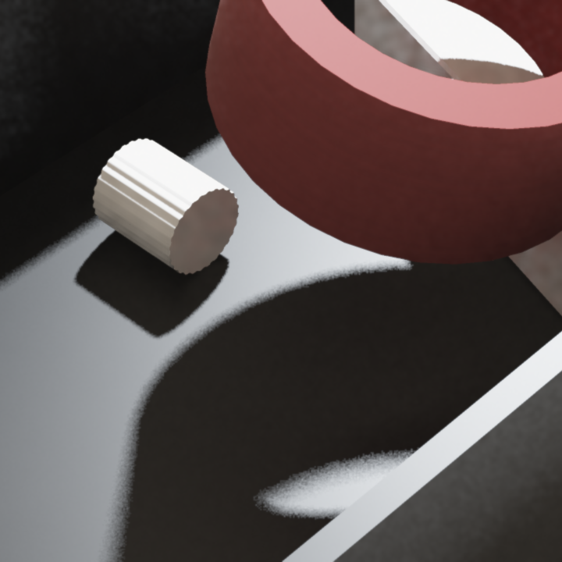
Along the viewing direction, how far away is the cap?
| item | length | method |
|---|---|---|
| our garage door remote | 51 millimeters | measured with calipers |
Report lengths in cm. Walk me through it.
Real span: about 3.7 cm
Opposite edges: (106, 165), (224, 244)
Apparent span = sqrt((224 - 106)^2 + (244 - 165)^2) = 142 px
Focal length: about 2280 px
Distance = focal length * real span / apparent span = 2280 * 3.7 / 142 = 59.4 cm
